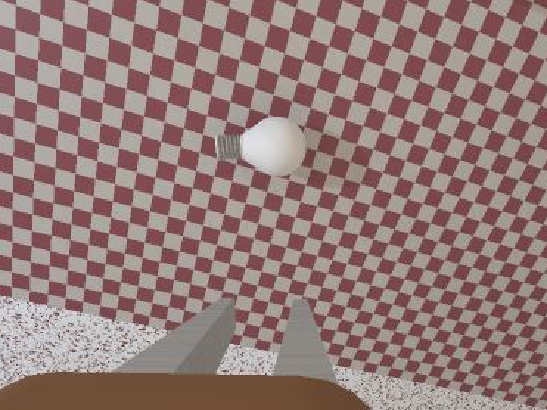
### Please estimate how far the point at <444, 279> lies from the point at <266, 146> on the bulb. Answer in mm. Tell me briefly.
approx 287 mm

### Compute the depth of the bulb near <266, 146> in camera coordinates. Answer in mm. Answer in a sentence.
It's roughly 418 mm from the lens.

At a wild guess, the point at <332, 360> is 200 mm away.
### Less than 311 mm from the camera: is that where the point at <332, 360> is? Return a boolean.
False

